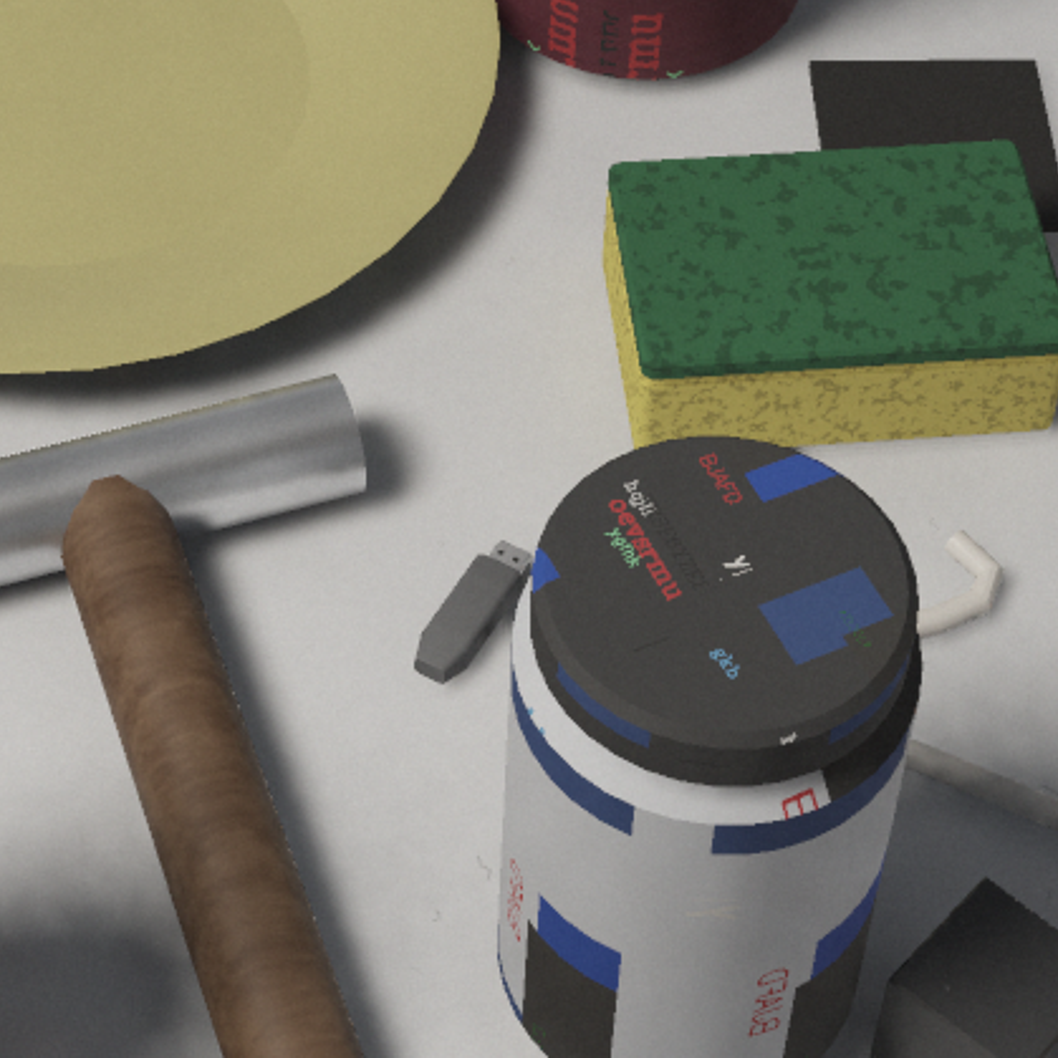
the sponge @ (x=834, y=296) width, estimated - 2.7 in
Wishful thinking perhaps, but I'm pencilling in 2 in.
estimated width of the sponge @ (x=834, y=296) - 2.7 in
